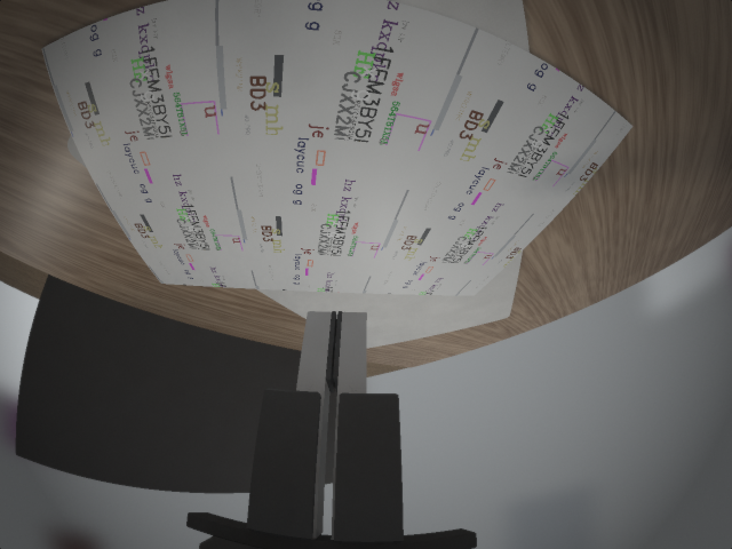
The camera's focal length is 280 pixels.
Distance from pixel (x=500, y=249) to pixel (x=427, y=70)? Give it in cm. 15
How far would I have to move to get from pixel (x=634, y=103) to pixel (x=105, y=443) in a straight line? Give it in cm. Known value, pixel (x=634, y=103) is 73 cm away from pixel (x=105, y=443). 73
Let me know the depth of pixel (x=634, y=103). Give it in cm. 8.2
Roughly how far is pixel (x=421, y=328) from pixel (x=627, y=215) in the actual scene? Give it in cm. 26.4
